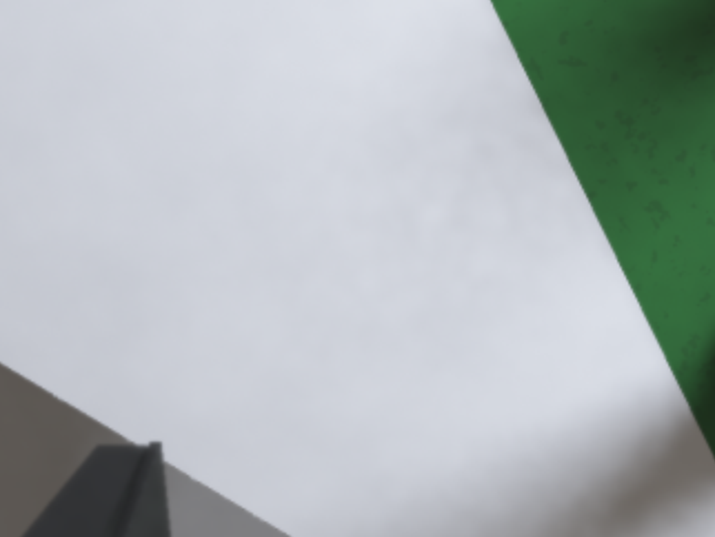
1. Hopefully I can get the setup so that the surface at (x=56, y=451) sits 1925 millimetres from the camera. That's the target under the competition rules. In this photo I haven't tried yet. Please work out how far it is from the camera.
1433 millimetres
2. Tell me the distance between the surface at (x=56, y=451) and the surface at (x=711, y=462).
906 millimetres
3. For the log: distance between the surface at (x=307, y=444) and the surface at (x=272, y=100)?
169 millimetres
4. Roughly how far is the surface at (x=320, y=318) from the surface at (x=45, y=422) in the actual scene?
844 millimetres
